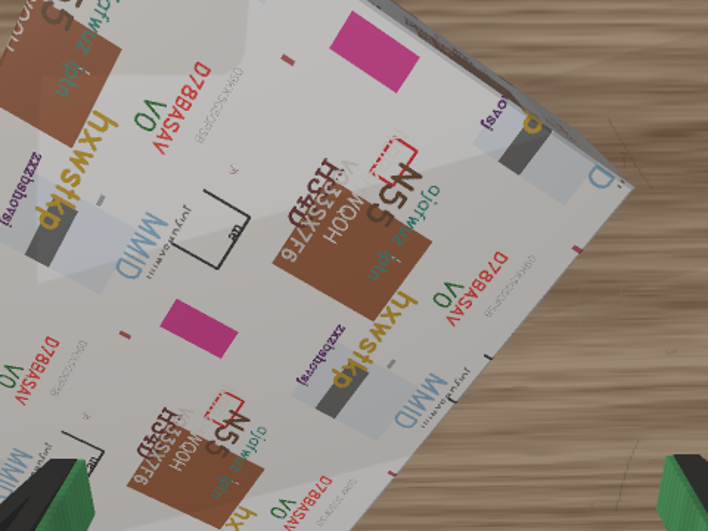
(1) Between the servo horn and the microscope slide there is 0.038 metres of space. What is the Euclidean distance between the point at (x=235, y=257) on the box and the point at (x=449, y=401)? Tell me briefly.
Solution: Just about 0.063 metres.
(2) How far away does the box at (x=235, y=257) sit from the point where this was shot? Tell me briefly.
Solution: 0.168 metres.
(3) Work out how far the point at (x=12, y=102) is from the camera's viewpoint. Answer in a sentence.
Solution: It's about 0.156 metres away.
